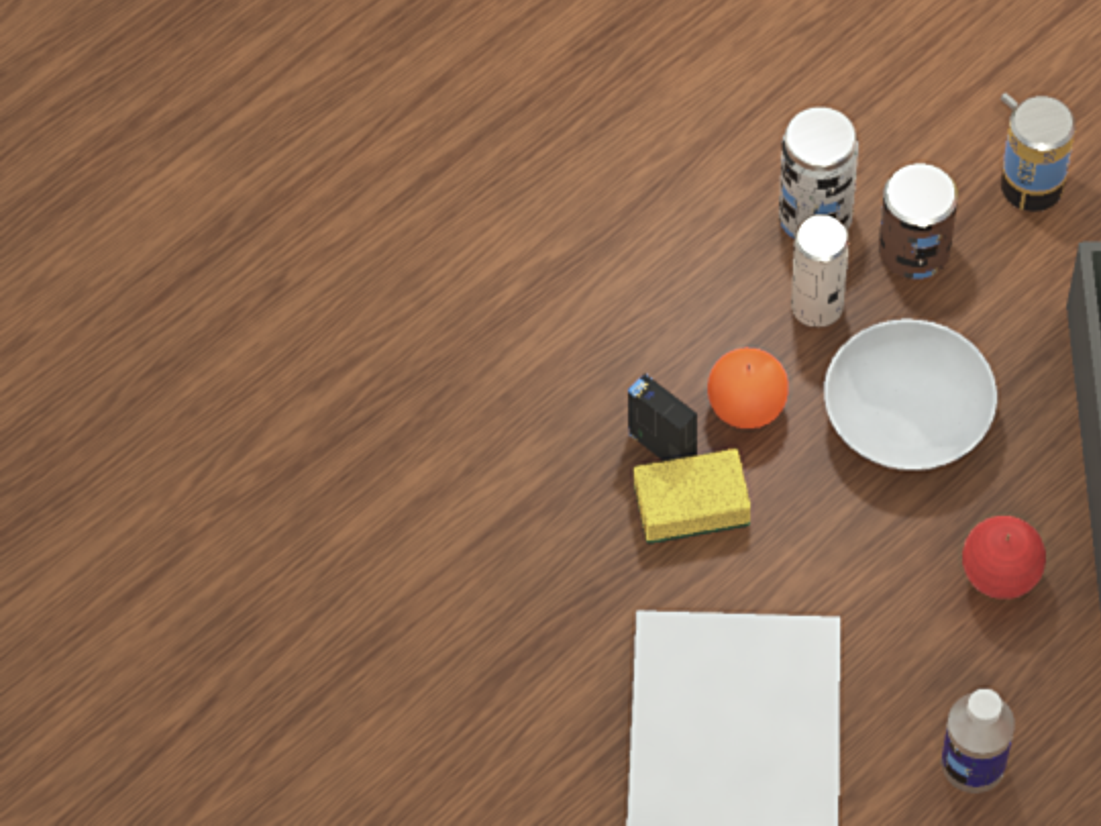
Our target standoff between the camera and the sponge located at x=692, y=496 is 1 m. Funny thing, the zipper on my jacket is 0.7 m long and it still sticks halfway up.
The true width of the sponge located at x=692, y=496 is 0.1 m.
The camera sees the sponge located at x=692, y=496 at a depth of 3.1 m.
